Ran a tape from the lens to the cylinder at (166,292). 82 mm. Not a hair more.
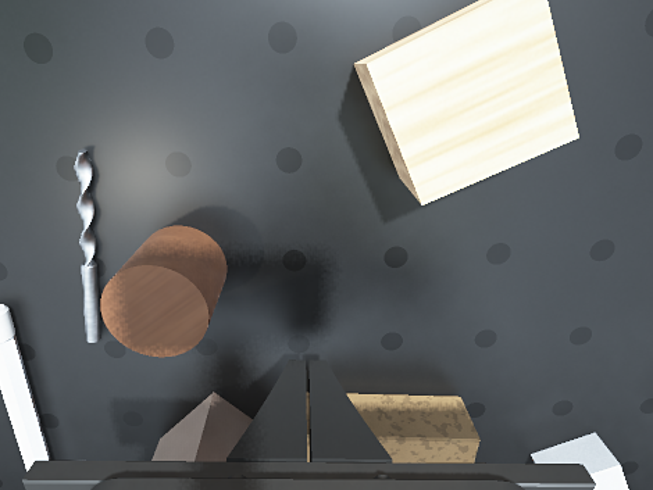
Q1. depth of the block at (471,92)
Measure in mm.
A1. 71 mm.

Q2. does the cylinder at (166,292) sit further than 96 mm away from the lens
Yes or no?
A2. No.

